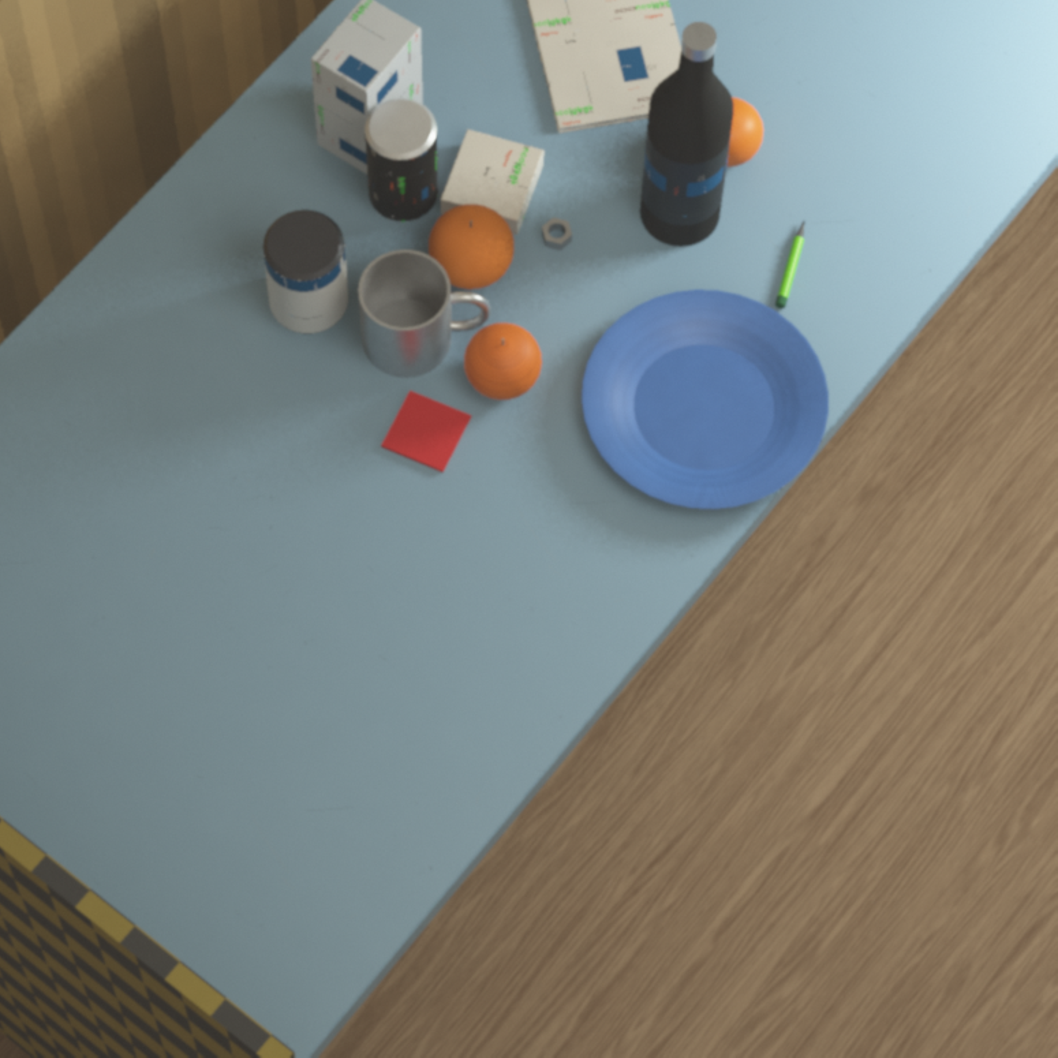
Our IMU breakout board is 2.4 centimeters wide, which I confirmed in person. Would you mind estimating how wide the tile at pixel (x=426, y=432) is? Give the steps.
Distance ≈ 297.3 cm
Edge pixels: (394, 418), (456, 443)
Size in the image = √((456 − 394)² + (443 − 418)²) = 67 px
Focal length ≈ 3250 px
Real size = distance × size in the image ÷ focal length = 297.3 × 67 ÷ 3250 = 6.1 cm
